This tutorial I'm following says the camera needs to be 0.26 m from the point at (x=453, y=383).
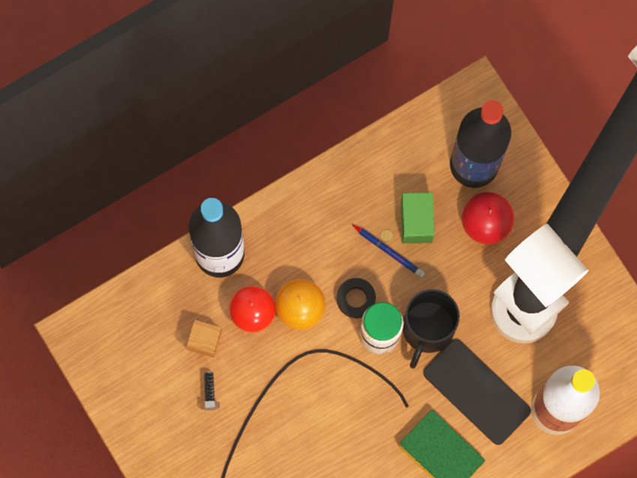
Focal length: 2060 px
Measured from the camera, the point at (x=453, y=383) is 3.09 m away.
